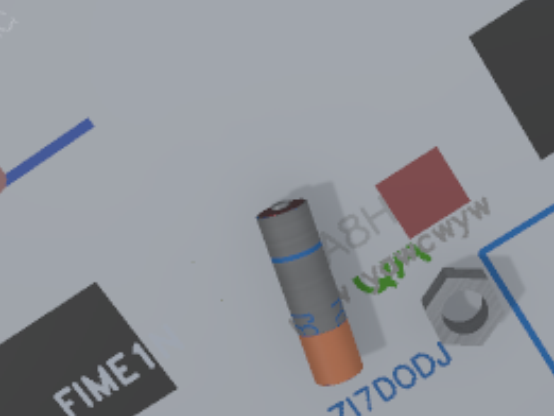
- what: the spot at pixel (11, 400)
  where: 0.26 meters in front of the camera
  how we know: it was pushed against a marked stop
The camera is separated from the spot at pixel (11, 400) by 0.26 meters.
